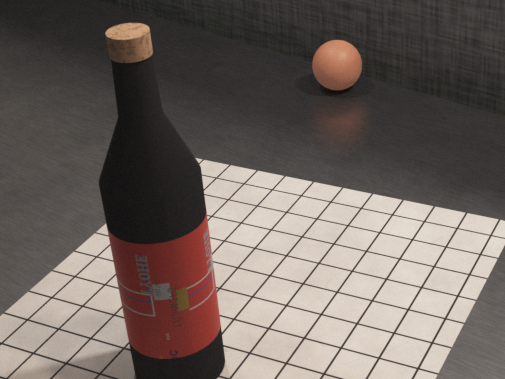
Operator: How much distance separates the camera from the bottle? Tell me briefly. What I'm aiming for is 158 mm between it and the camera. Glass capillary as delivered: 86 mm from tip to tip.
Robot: Roughly 711 mm from the viewpoint.
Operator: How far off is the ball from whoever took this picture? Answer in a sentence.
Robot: I'd estimate 1229 mm.
